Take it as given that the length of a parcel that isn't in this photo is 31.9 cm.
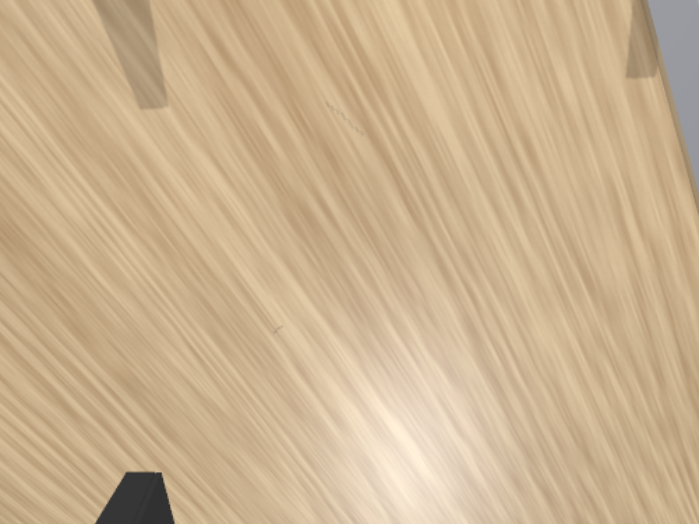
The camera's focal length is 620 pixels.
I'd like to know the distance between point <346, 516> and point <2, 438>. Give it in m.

0.106 m

